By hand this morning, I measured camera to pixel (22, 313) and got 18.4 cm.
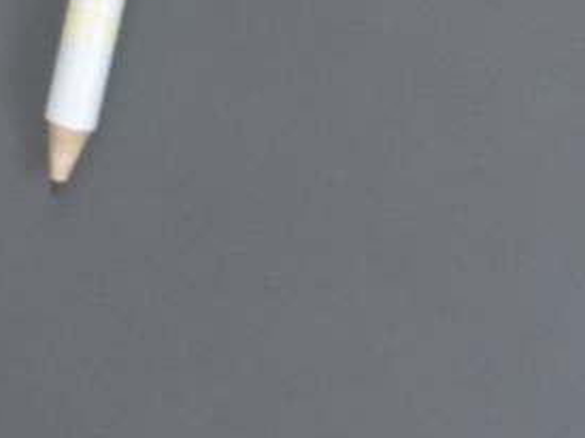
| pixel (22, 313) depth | 18.4 cm |
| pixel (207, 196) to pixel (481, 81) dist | 5.4 cm |
